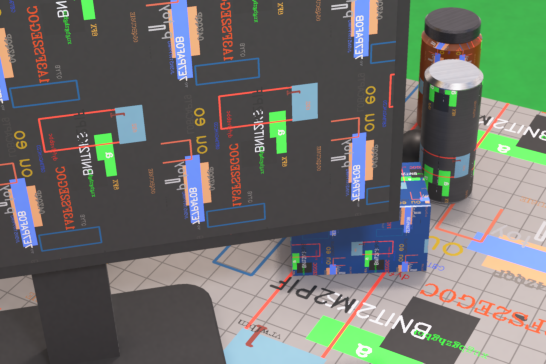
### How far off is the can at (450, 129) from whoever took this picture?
Approx. 97 centimetres.

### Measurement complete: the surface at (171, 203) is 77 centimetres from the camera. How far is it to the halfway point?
38.5 centimetres.

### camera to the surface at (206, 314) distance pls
Approx. 89.6 centimetres.

